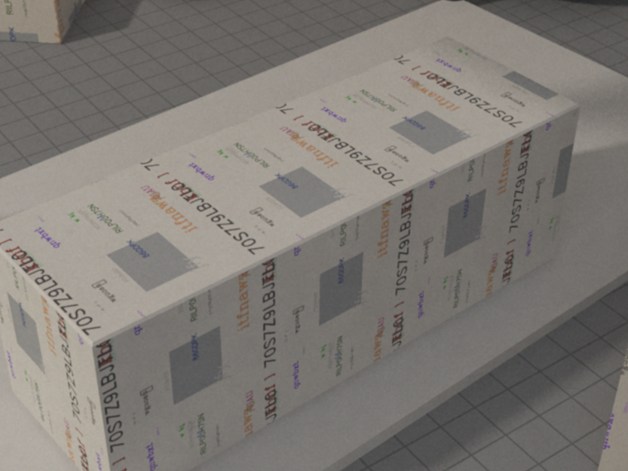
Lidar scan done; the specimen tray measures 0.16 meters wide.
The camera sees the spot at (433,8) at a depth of 0.62 meters.
